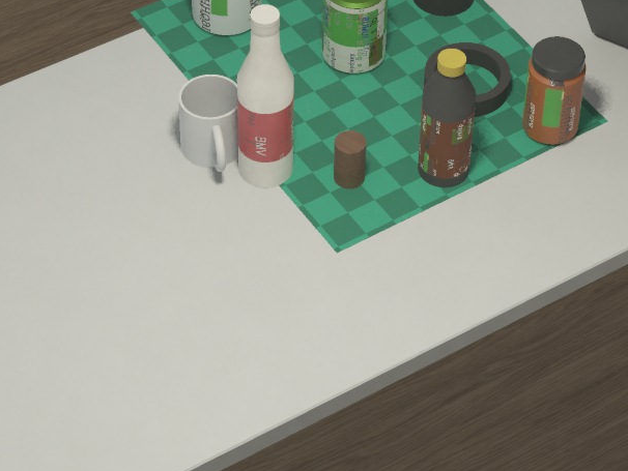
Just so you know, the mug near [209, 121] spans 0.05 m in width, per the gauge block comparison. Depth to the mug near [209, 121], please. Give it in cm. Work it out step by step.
Actual size ≈ 5.0 cm (from the question)
Endpoints: (180, 123), (237, 122)
Size in the image = √((237 - 180)² + (123 - 122)²) = 57 px
Focal length ≈ 2190 px
Distance = focal length × actual size / size in the image = 2190 × 5.0 / 57 = 192.1 cm
